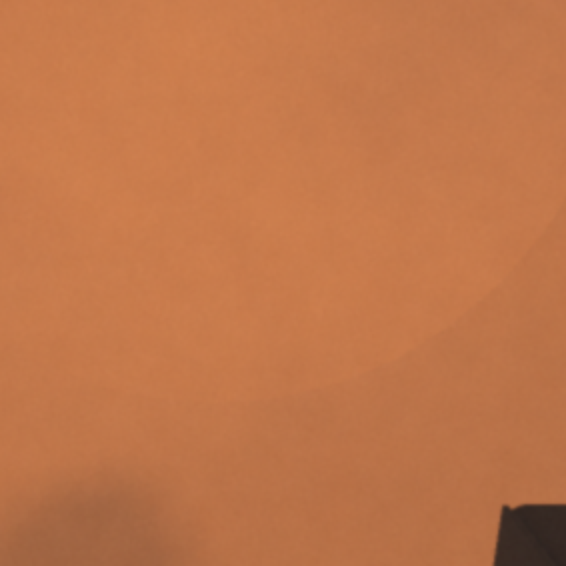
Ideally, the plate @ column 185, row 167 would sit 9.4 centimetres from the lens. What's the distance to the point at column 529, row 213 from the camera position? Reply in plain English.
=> I'd say 12.7 centimetres.
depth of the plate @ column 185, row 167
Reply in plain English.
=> It's roughly 11.6 centimetres from the lens.
